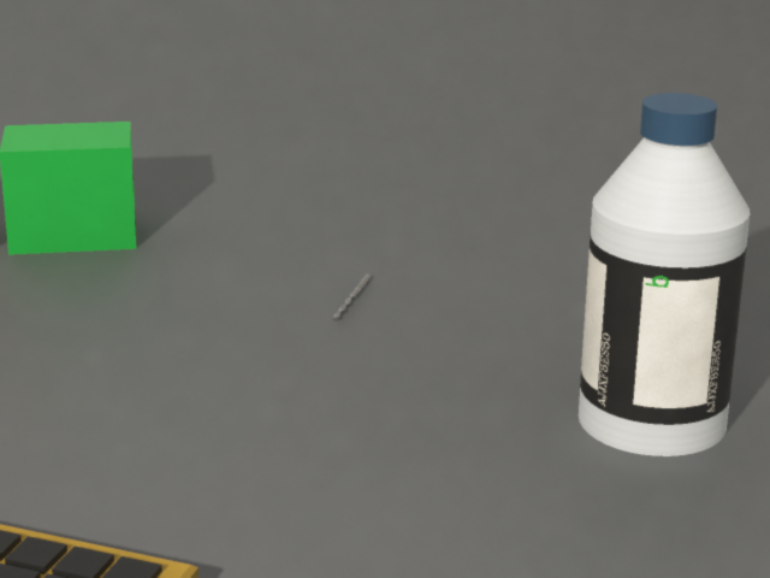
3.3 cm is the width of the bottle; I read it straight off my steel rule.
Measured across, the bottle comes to 3.3 cm.
